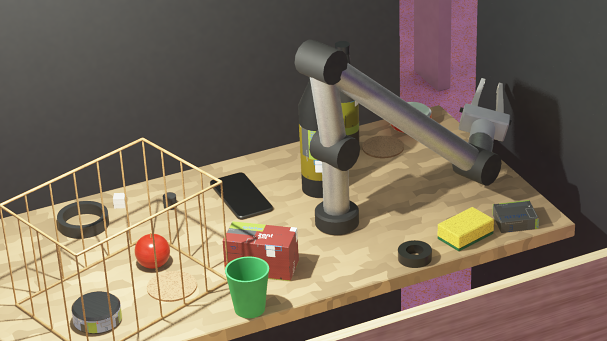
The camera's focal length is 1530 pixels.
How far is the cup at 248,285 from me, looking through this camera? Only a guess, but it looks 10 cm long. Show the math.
Actual size ≈ 10.6 cm
Opposite edges: (246, 256), (246, 318)
Size in pixels = 318 - 256 = 62 px
Depth = focal length · actual size / size in pixels = 1530 · 10.6 / 62 = 261.6 cm
